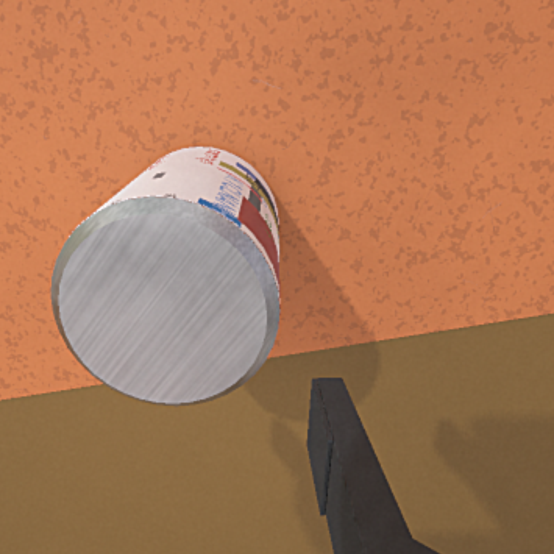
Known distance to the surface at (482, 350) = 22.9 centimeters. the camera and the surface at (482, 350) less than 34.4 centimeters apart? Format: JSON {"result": true}
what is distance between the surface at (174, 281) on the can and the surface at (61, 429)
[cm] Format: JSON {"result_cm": 16.5}
